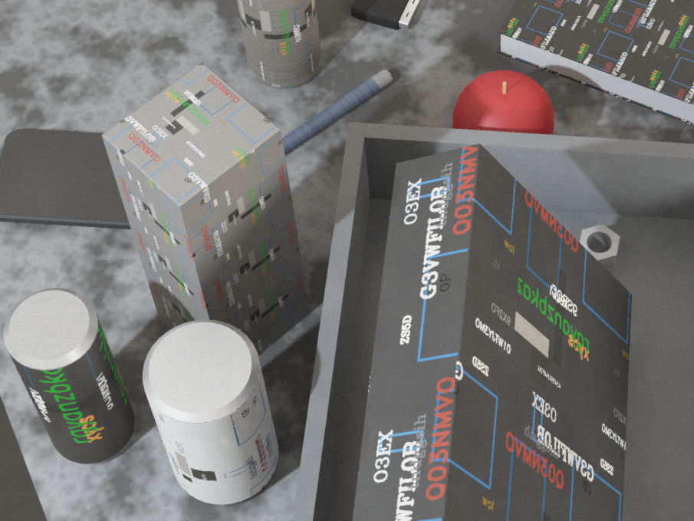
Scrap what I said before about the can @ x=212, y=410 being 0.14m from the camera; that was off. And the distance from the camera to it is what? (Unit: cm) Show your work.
Actual size ≈ 6.3 cm
Edges: (157, 426), (267, 398)
Apparent size = √((267 - 157)² + (426 - 398)²) = 114 px
Focal length ≈ 1700 px
Distance = focal length · actual size / apparent size = 1700 · 6.3 / 114 = 93.9 cm
